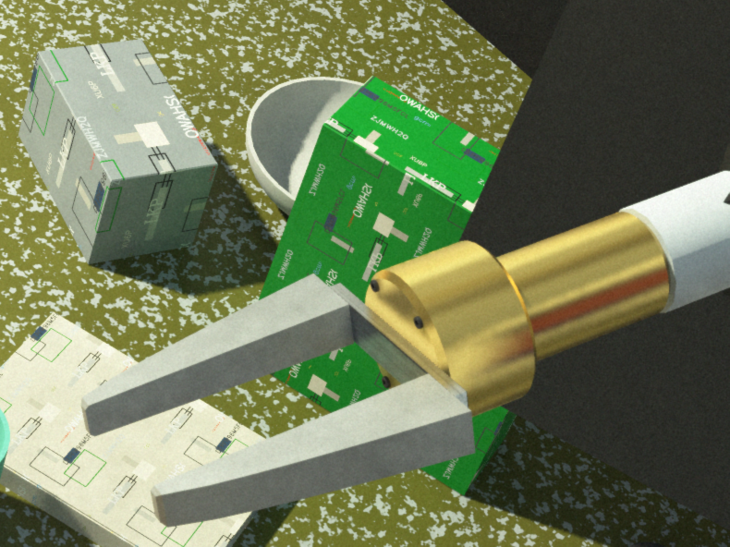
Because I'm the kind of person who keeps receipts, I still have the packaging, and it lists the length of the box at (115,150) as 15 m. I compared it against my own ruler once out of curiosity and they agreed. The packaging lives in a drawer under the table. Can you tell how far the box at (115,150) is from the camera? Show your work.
15 m can't be right, so I'll go by the picture.
True span ≈ 14.9 cm
Edge pixels: (63, 48), (171, 248)
Apparent span = sqrt((171 - 63)^2 + (248 - 48)^2) = 227 px
Focal length ≈ 2050 px
Depth = focal length * true span / apparent span = 2050 * 14.9 / 227 = 134.6 cm
